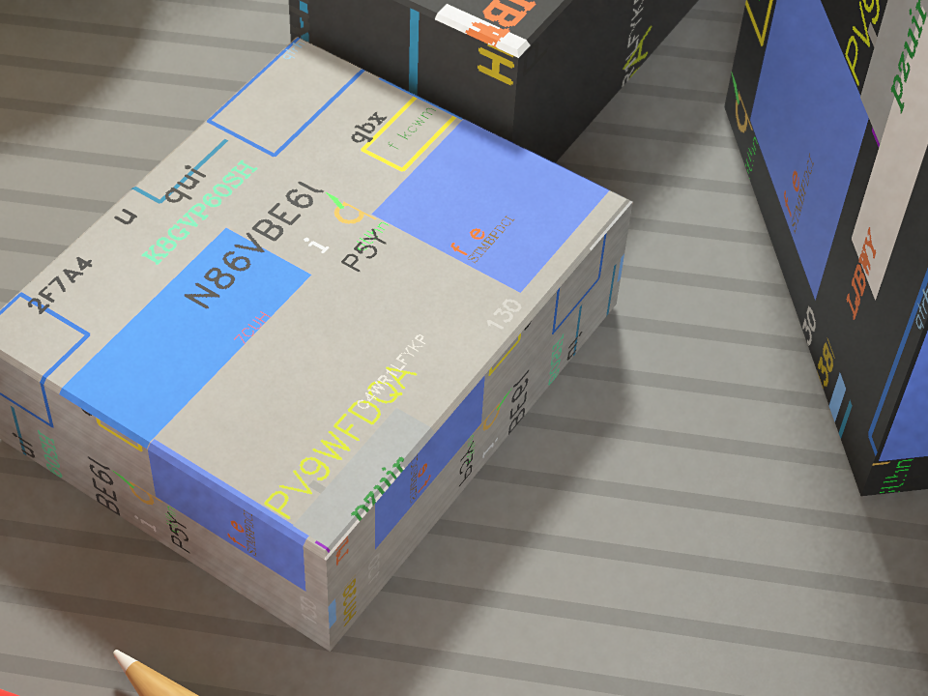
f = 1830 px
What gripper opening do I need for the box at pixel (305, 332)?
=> ~73 mm
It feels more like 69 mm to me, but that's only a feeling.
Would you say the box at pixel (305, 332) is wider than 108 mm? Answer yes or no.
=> No
